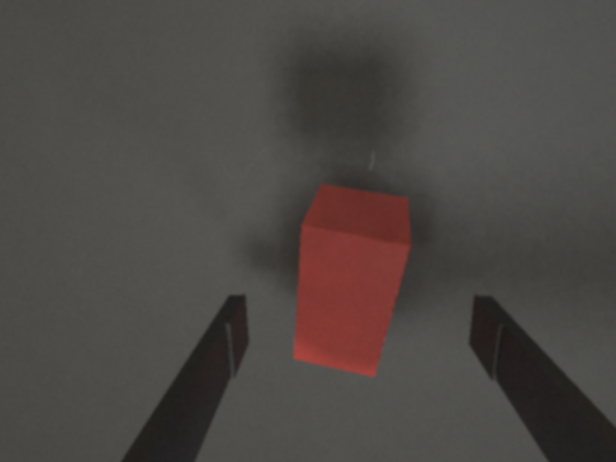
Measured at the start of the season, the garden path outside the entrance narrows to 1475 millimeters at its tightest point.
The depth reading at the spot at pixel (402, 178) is 139 millimeters.
